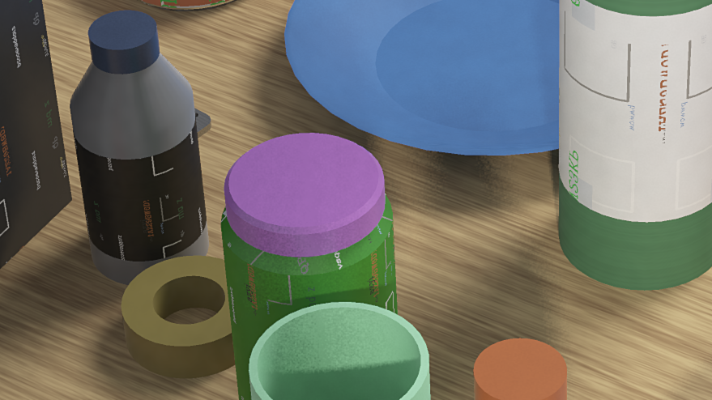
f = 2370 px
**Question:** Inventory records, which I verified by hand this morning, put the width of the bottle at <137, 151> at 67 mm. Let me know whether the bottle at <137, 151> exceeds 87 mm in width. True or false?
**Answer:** False

